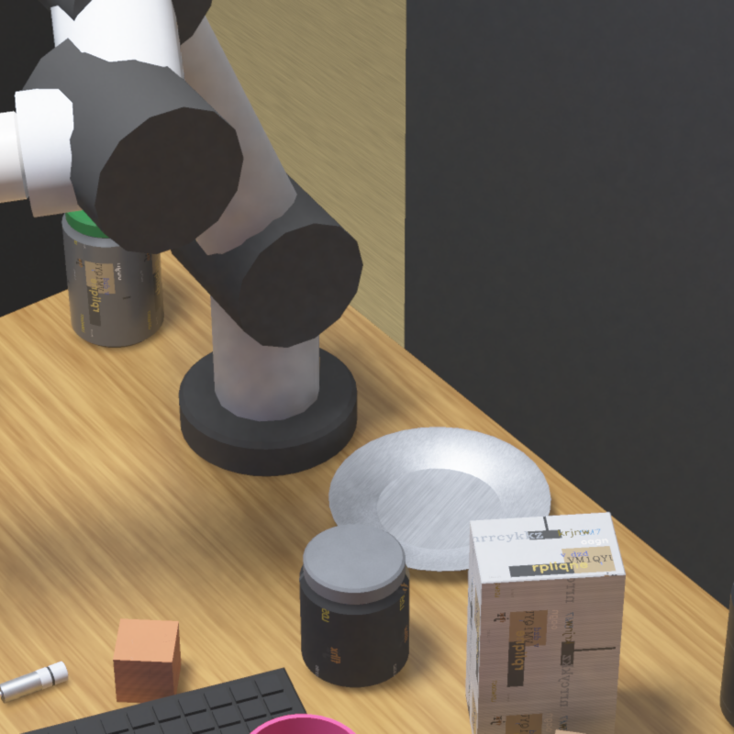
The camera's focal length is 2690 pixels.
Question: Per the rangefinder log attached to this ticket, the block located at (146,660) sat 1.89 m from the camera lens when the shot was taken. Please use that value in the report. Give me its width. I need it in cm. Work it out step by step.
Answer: Distance from the camera ≈ 189.0 cm (as stated)
Edge pixels: (113, 660), (180, 660)
Size in pixels = 180 - 113 = 67 px
Actual size = distance from the camera × size in pixels / focal length = 189.0 × 67 / 2690 = 4.7 cm
